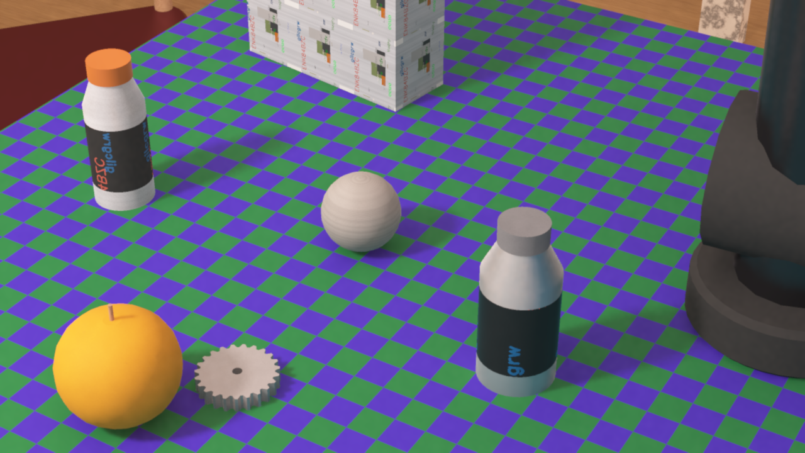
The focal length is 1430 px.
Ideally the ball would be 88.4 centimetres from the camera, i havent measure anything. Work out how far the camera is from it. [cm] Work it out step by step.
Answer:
Physical size ≈ 5.2 cm
Edges: (321, 211), (400, 211)
Size in pixels = 400 - 321 = 79 px
Depth = focal length × physical size / size in pixels = 1430 × 5.2 / 79 = 94.1 cm
